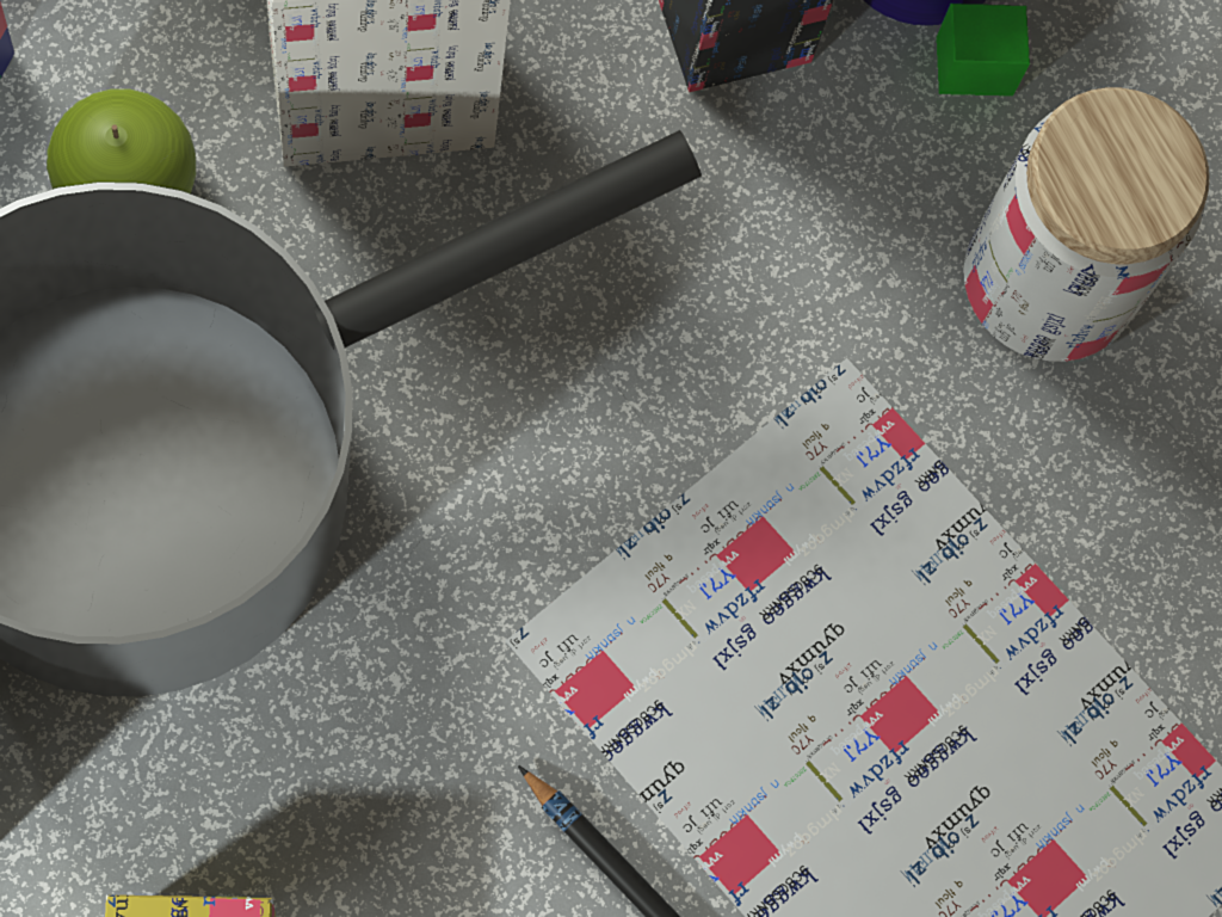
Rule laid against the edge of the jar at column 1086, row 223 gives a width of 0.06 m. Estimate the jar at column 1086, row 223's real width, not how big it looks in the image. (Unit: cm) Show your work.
Real size = 6.0 cm, as given
There's nothing to calculate: the width is 6.0 cm.
